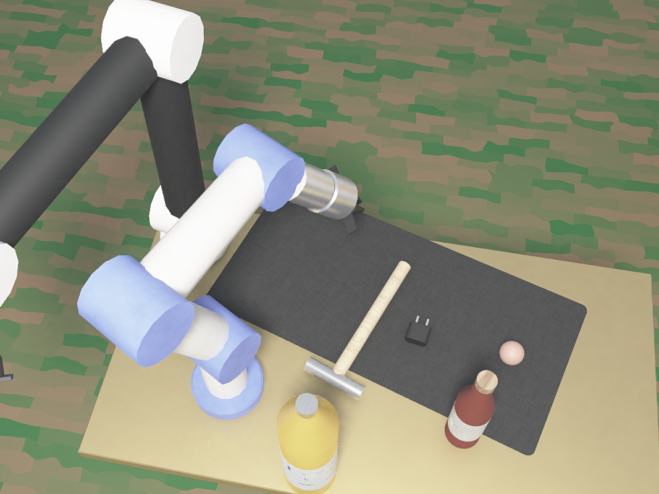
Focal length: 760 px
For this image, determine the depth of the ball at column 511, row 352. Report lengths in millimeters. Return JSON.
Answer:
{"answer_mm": 1332}
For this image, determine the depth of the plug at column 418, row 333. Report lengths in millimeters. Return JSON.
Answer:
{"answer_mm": 1372}
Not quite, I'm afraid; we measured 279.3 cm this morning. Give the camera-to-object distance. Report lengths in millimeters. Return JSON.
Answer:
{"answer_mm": 2793}
